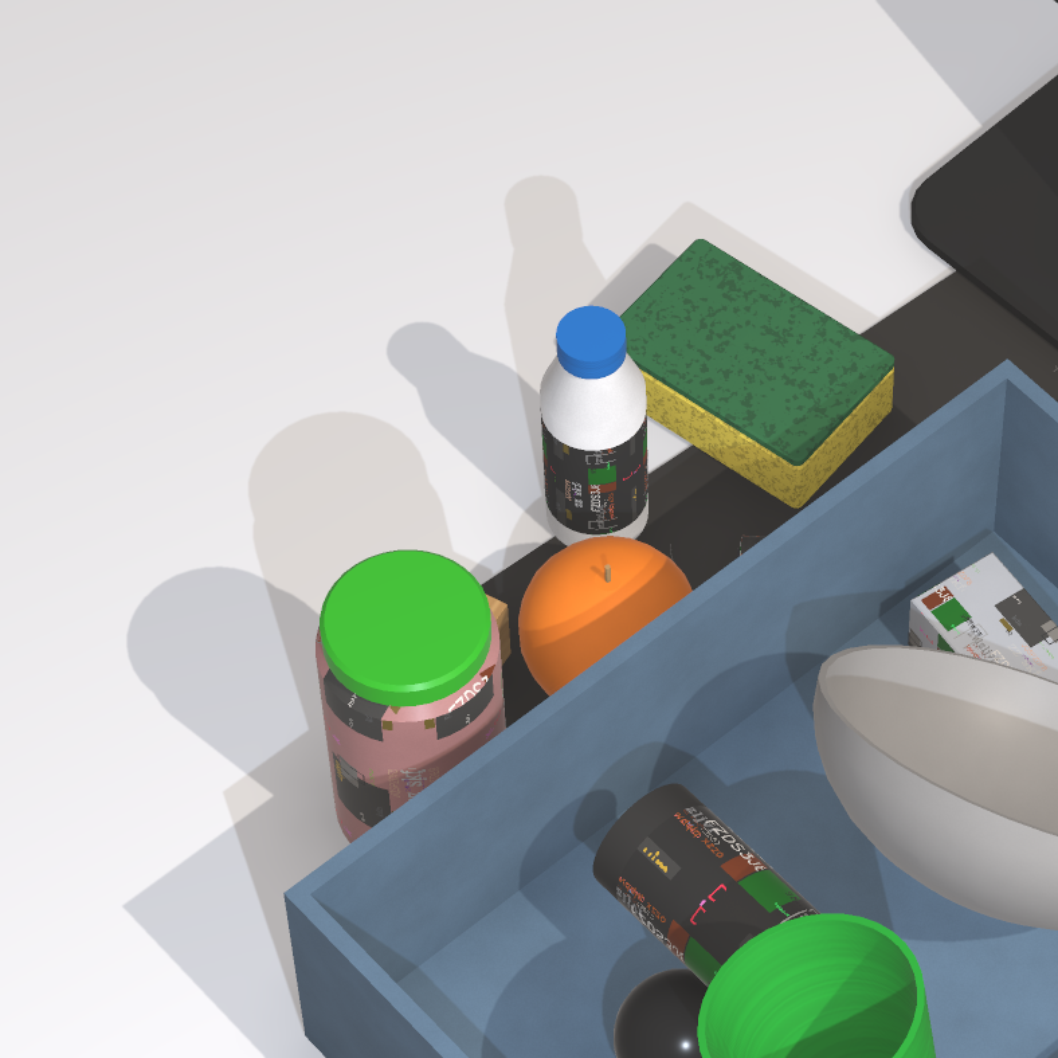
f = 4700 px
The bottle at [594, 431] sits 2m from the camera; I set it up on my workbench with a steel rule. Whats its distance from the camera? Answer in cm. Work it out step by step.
Depth = 200.0 cm, as given
No estimate is needed, so the answer is 200.0 cm.
